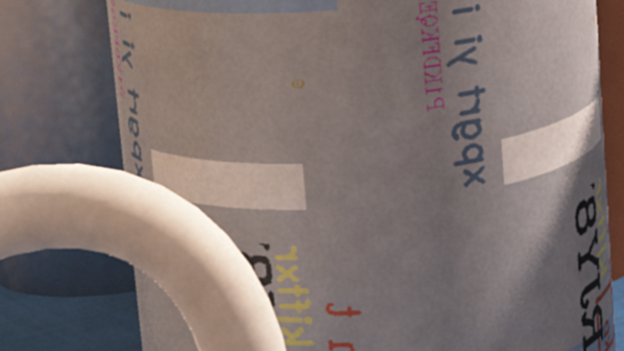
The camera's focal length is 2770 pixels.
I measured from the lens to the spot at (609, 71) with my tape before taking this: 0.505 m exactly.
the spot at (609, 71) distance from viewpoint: 0.505 m
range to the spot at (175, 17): 0.396 m
